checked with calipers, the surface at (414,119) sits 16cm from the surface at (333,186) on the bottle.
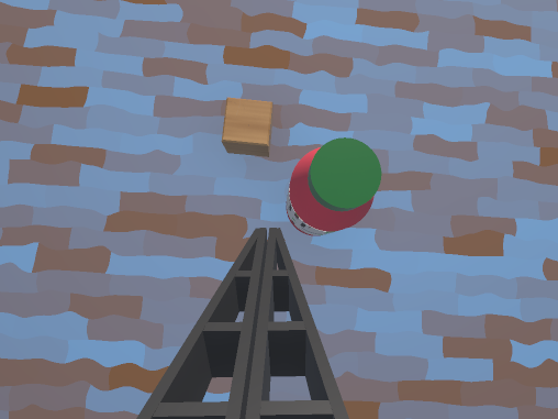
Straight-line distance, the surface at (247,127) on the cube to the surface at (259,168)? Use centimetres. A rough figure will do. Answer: 4cm
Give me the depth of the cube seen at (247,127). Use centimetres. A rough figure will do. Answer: 23cm
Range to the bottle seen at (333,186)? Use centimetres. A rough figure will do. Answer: 14cm
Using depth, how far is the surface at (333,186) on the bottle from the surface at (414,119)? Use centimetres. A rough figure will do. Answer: 16cm
